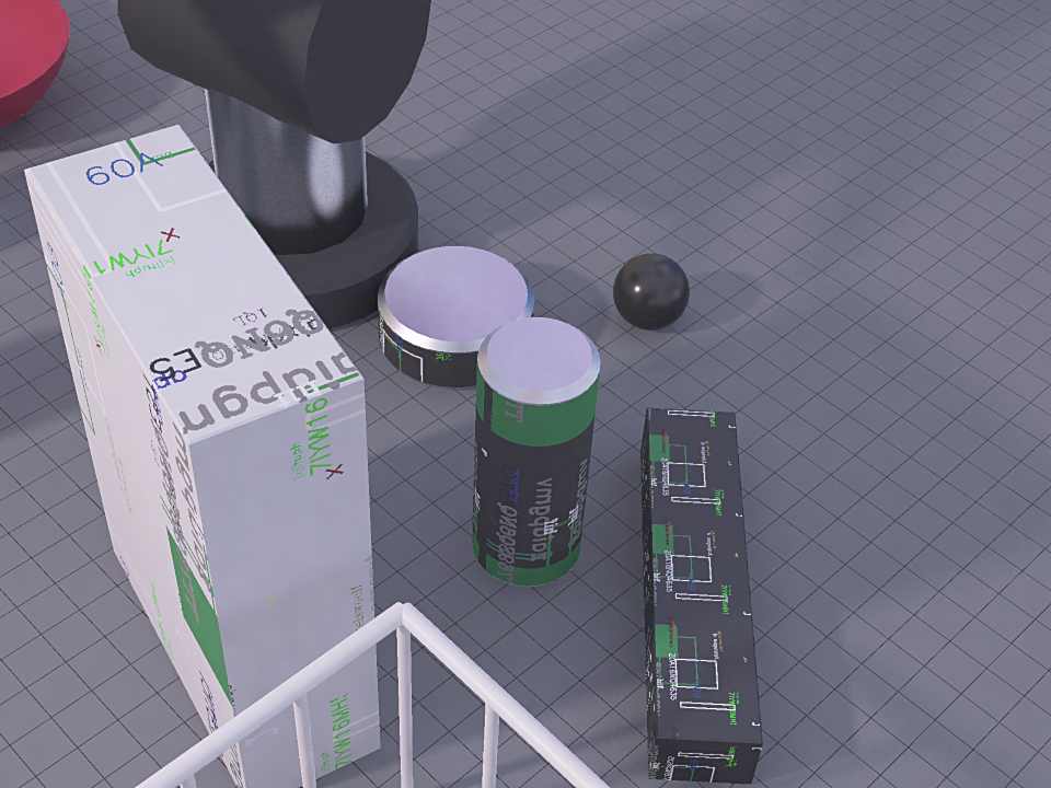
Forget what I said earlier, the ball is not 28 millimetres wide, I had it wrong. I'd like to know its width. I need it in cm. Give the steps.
Depth ~ 85.0 cm
Edge pixels: (613, 291), (689, 291)
Apparent size = 689 - 613 = 76 px
Focal length ~ 1550 px
True size = depth * apparent size / focal length = 85.0 * 76 / 1550 = 4.2 cm
